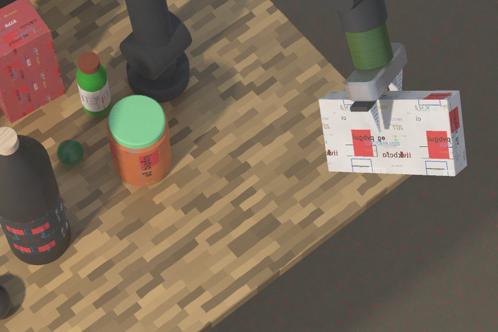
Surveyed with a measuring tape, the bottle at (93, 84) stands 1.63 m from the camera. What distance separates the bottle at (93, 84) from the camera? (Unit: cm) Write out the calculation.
Distance = 163.0 cm (from the question)
There's nothing to calculate: the depth is 163.0 cm.
